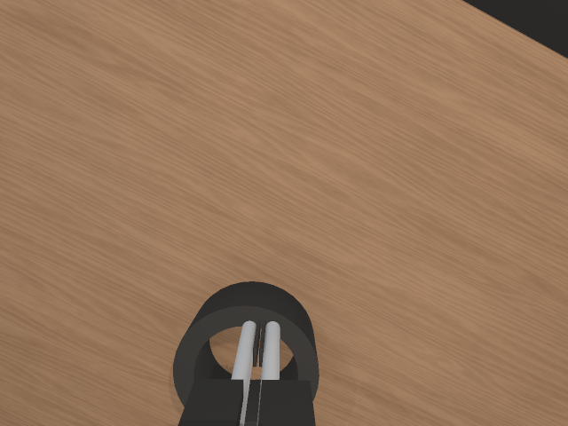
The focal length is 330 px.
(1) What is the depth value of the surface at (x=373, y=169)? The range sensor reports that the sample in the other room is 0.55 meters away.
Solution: 0.264 meters
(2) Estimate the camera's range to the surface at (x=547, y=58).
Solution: 0.249 meters
